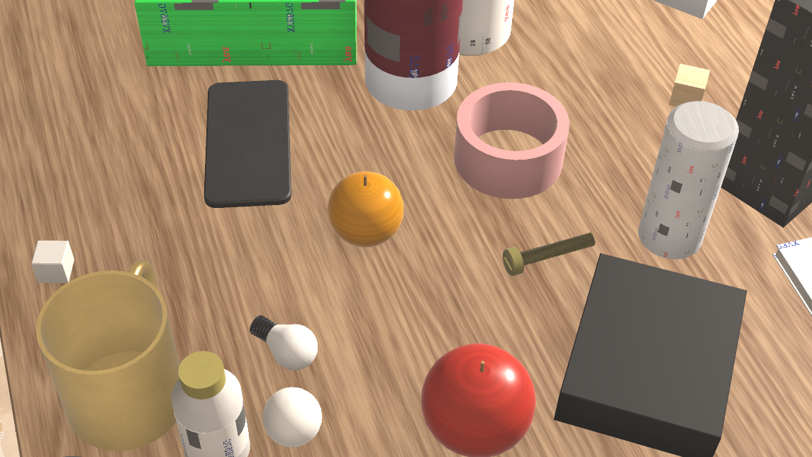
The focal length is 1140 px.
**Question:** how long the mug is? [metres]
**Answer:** 0.131 m.

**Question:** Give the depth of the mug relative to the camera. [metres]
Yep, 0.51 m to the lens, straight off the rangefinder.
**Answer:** 0.51 m.

